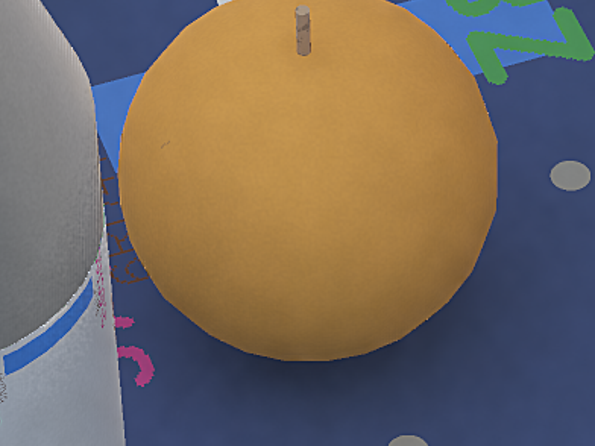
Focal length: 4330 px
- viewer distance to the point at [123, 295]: 808 mm
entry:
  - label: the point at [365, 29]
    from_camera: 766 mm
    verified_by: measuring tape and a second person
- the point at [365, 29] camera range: 766 mm
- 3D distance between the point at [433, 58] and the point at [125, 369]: 84 mm
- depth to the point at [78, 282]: 656 mm
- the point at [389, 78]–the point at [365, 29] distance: 12 mm
